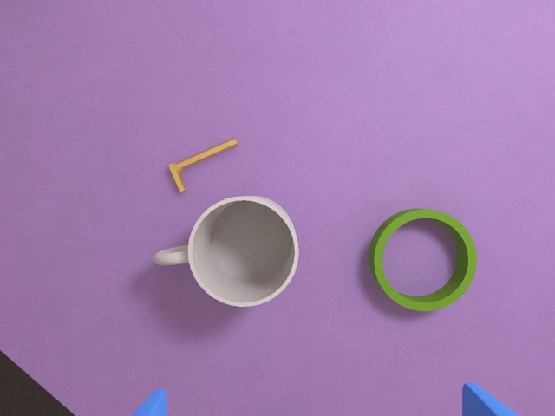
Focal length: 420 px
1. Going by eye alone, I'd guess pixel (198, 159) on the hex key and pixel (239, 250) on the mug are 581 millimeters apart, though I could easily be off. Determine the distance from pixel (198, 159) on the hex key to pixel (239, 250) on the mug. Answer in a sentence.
The vector from pixel (198, 159) on the hex key to pixel (239, 250) on the mug has a length of 93 millimeters.
